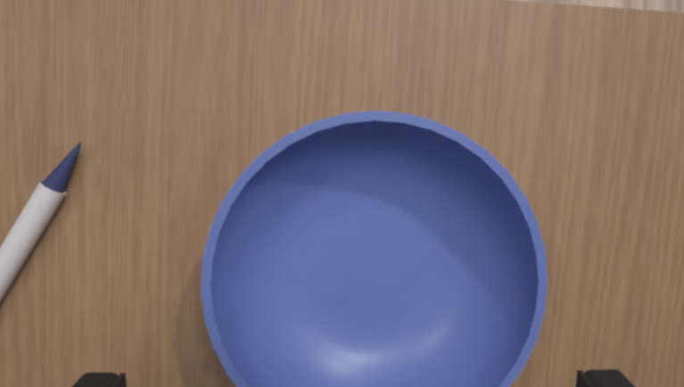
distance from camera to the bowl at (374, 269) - 20.3 cm
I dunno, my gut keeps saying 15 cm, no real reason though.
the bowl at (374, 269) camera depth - 20.3 cm
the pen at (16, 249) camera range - 19.4 cm
